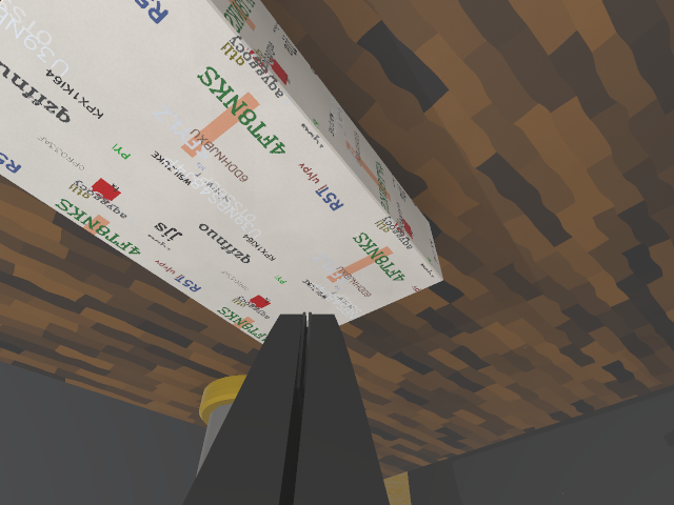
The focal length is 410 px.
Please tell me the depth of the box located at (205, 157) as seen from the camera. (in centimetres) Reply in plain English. 15.6 centimeters or so.
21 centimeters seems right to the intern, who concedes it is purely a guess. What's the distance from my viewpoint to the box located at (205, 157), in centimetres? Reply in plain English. Maybe 15.6 centimeters.
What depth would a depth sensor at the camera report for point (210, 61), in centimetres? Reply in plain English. I'd say 13.1 centimeters.
